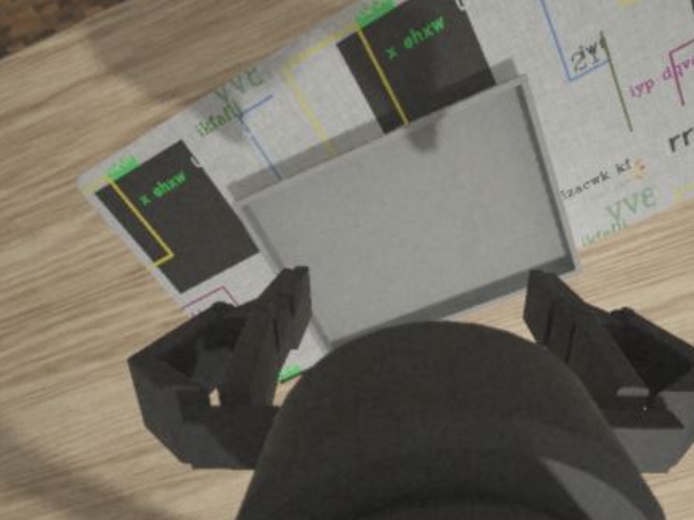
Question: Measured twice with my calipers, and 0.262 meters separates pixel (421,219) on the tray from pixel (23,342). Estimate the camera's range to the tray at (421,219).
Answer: The depth is 0.194 meters.

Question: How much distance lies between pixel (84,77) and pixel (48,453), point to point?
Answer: I get 0.269 meters.

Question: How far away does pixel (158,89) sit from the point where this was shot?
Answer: 0.189 meters from the camera.

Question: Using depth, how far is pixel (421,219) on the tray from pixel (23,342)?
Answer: It comes to 0.262 meters.

